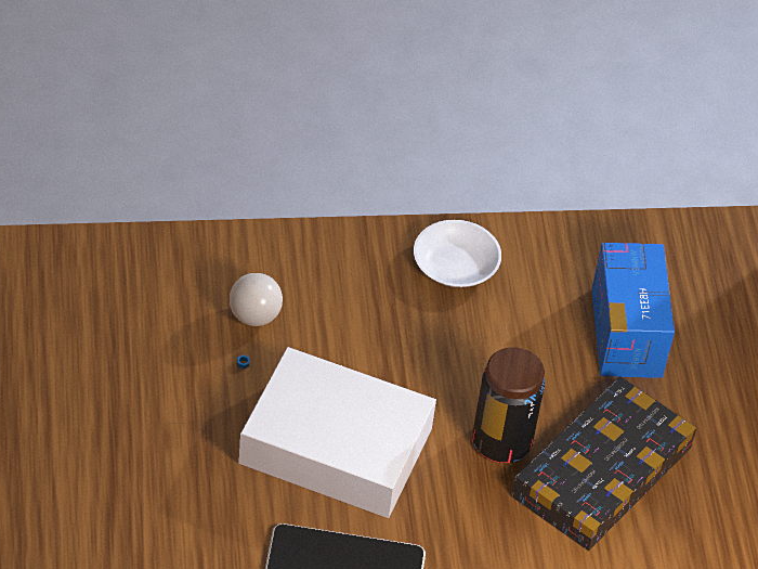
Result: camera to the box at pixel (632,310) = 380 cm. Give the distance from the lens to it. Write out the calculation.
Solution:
Distance from the camera ~ 380.0 cm, as given
So the depth is 380.0 cm.
